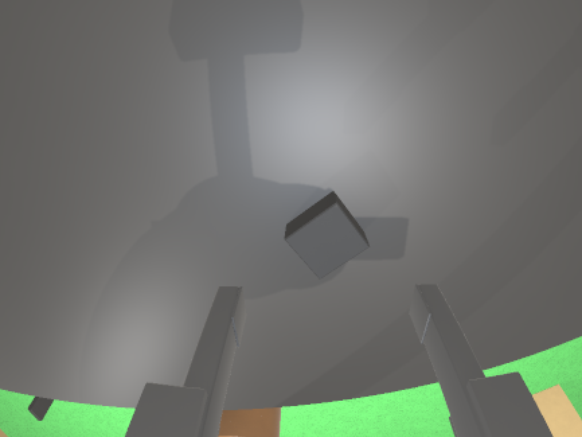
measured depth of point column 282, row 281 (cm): 21.5
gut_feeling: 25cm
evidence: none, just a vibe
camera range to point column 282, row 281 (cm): 21.5
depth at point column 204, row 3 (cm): 15.2
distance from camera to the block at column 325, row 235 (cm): 17.6
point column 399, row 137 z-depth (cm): 17.7
